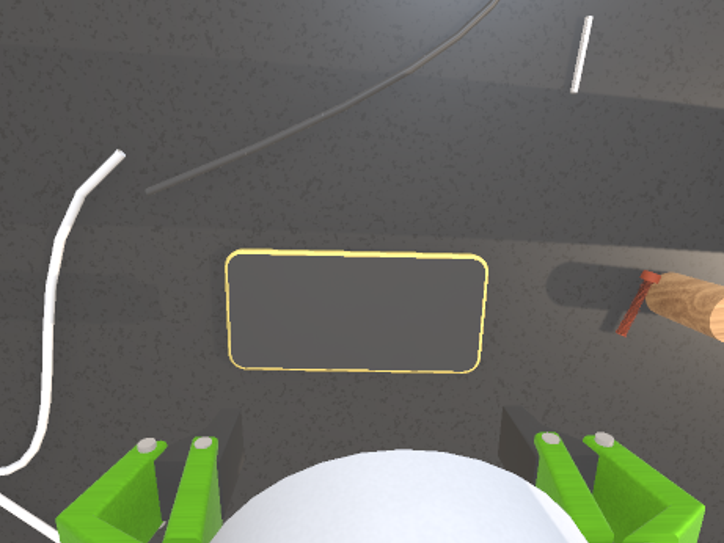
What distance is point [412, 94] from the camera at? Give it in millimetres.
224 mm.
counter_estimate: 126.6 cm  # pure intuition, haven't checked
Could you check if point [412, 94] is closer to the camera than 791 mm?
Yes.
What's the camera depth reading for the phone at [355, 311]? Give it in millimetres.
238 mm.
